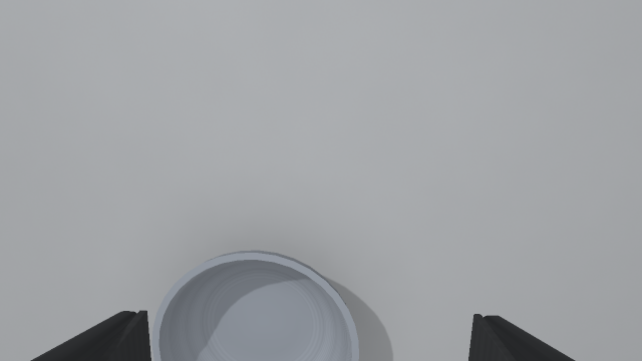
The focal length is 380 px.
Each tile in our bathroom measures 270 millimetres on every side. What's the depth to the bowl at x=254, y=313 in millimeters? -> 181 millimetres from the camera.
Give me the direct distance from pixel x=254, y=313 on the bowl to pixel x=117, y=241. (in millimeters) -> Around 73 millimetres.
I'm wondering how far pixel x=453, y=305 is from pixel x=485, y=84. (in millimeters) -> I'd say 102 millimetres.
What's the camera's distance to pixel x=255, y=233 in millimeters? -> About 177 millimetres.
